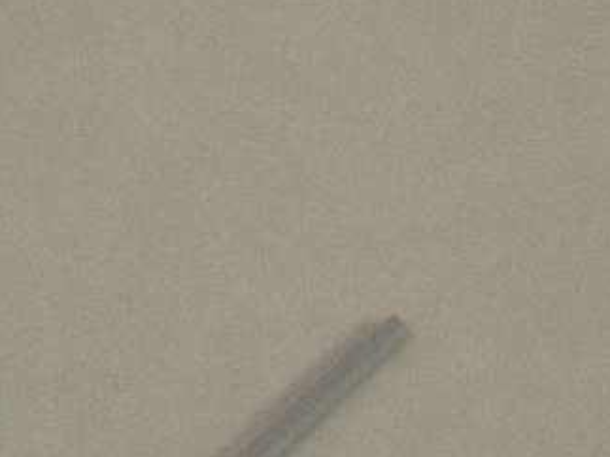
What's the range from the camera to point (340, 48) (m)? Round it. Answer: Roughly 0.25 meters
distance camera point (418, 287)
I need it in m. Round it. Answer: Roughly 0.22 meters
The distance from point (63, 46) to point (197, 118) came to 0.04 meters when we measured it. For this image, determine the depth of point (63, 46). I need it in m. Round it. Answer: Roughly 0.25 meters
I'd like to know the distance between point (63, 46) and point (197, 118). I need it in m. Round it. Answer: 0.04 meters
